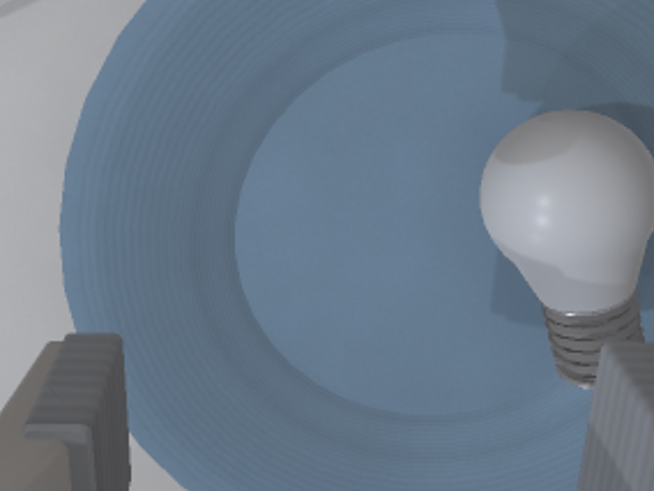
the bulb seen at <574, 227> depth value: 14.4cm
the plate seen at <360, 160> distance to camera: 16.8cm
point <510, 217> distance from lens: 14.9cm
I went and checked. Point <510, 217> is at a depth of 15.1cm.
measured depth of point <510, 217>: 15.1cm
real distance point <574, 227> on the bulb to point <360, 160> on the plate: 4.4cm
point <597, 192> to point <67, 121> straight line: 9.9cm
